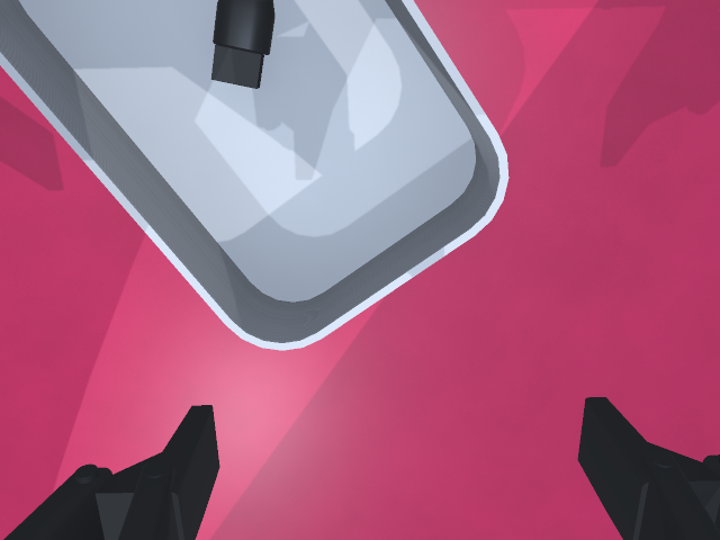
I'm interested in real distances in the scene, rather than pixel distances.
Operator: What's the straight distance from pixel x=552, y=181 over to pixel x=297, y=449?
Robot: 0.16 m.
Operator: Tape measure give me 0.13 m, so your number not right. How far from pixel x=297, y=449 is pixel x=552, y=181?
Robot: 0.13 m.
